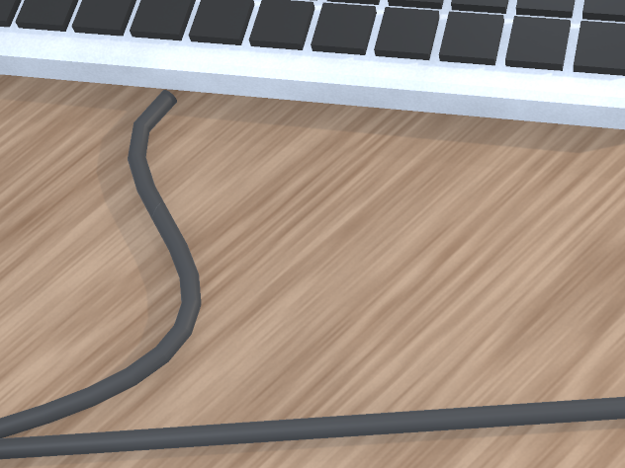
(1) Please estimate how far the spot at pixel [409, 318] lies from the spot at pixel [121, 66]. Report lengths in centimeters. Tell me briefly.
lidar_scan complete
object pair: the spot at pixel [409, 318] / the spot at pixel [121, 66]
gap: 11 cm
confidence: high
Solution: 11 cm
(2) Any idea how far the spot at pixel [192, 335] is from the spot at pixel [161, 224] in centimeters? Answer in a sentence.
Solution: I get 3.2 cm.
